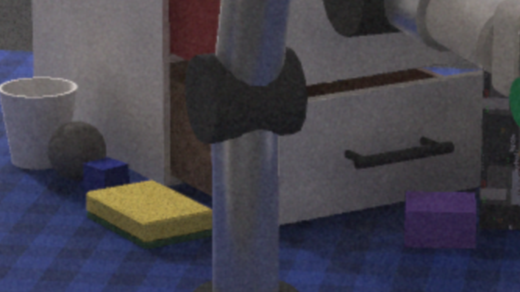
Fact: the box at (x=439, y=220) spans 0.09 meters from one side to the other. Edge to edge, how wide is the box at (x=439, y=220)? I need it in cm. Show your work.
Real size = 9.0 cm (from the question)
So the width is 9.0 cm.
